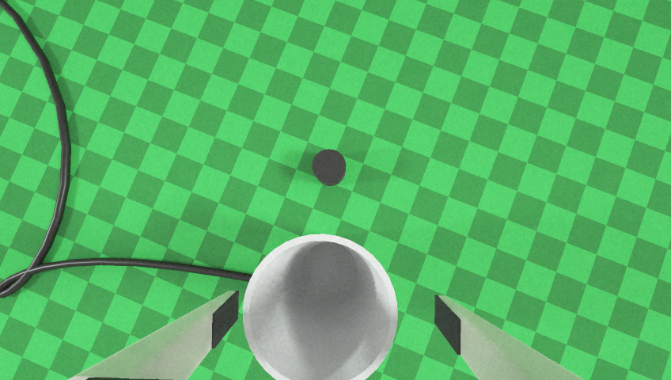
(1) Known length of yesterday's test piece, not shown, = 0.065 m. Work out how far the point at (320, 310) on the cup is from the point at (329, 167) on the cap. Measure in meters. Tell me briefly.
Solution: Roughly 0.097 m in a straight line.
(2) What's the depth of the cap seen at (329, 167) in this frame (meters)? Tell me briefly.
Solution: About 0.193 m.
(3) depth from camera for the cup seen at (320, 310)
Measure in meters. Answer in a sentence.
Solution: It's roughly 0.187 m from the lens.
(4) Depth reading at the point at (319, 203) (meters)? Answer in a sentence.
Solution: I'd say 0.217 m.
